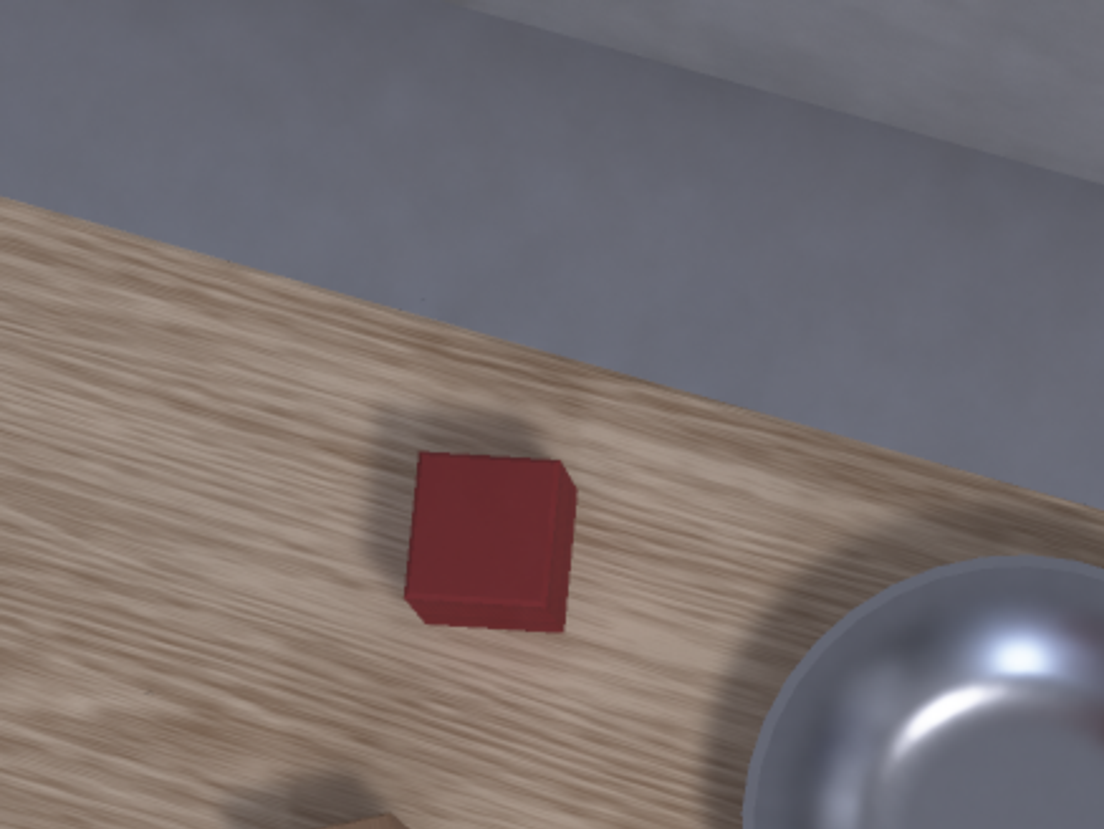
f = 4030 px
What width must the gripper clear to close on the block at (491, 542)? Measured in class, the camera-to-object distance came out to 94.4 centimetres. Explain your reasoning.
Distance from the camera: about 94.4 cm (given)
Opposite edges: (409, 534), (573, 549)
Apparent size = sqrt((573 - 409)^2 + (549 - 534)^2) = 165 px
Physical size = distance from the camera * apparent size / focal length = 94.4 * 165 / 4030 = 3.9 cm
